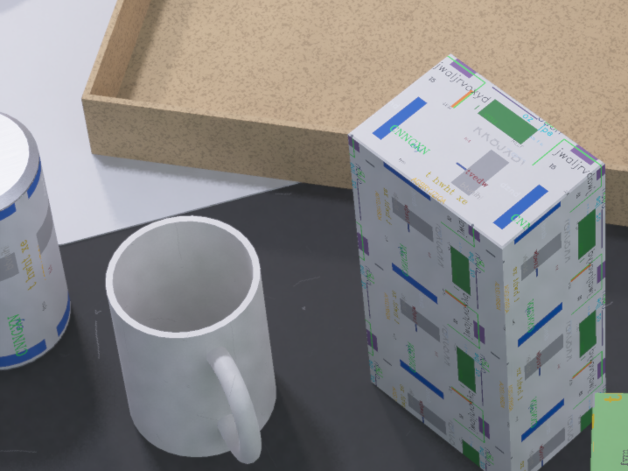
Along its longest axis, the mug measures 0.11 meters.
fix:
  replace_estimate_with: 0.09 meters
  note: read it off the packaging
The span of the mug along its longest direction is 0.09 meters.
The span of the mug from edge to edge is 0.05 meters.
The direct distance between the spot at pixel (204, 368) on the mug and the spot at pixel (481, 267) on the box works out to 0.12 meters.
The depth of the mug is 1.16 meters.
